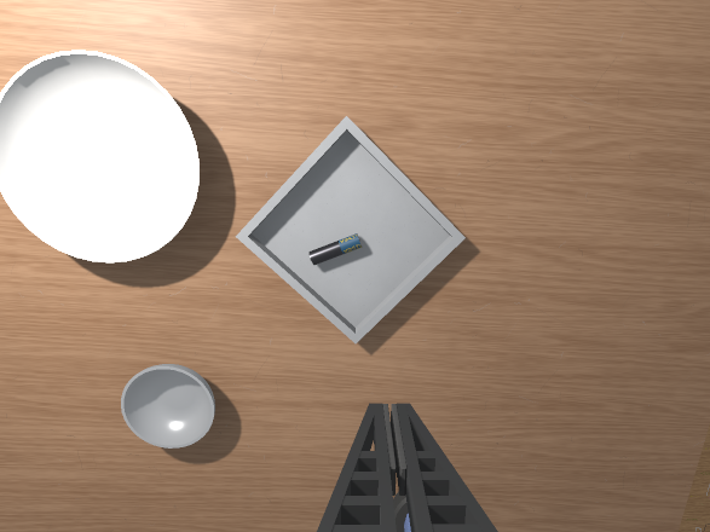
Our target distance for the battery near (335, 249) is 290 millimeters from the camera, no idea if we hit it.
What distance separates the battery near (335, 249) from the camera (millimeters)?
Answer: 405 millimeters
